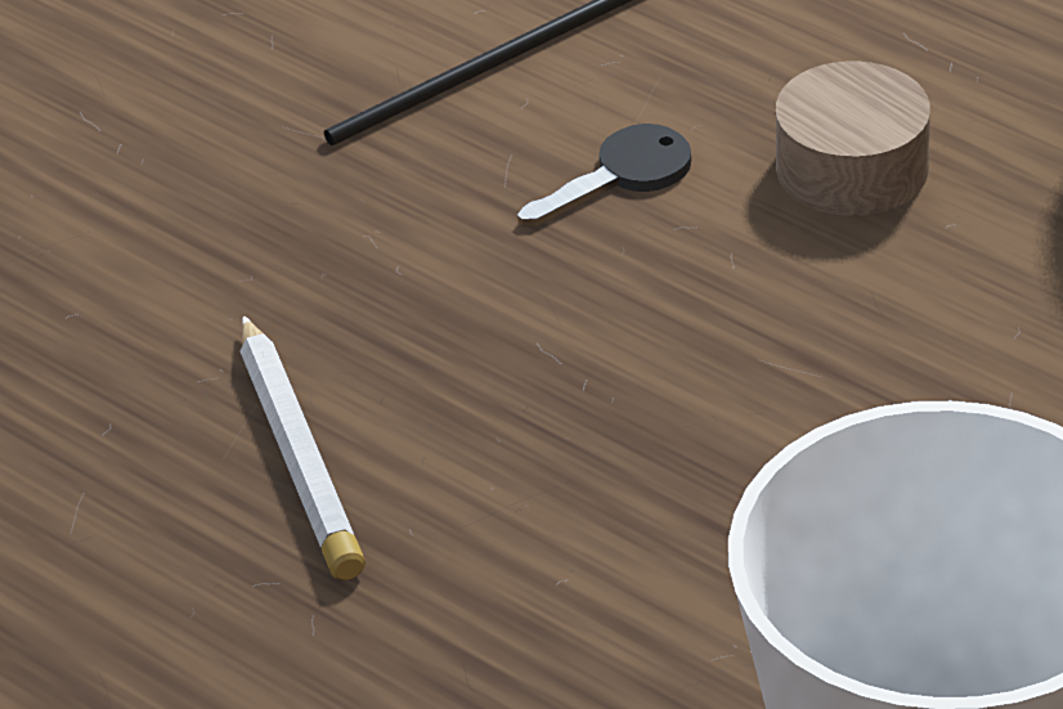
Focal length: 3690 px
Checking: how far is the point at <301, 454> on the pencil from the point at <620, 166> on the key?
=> 136 mm
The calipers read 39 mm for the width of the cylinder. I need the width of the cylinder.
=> 39 mm
